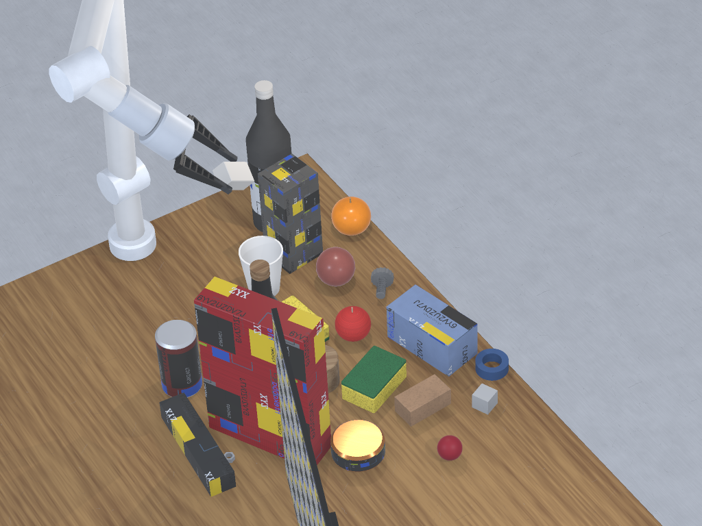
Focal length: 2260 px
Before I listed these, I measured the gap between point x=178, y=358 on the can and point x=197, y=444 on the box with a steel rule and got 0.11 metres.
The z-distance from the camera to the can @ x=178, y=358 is 2.66 metres.
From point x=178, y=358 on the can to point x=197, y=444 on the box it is 0.11 metres.
